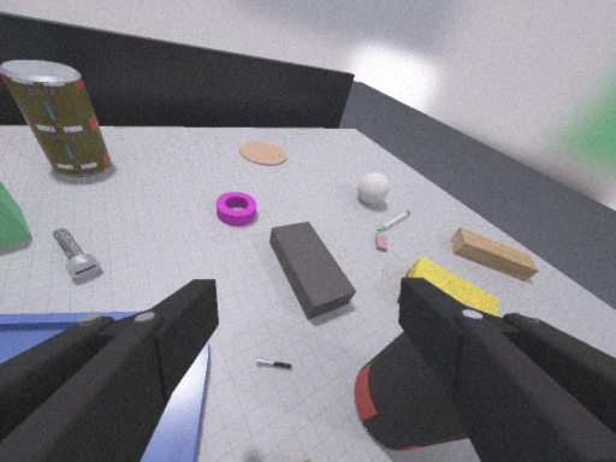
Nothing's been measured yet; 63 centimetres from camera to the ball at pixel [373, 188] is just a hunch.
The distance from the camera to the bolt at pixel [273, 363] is 21.1 centimetres.
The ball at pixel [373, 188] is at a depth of 41.1 centimetres.
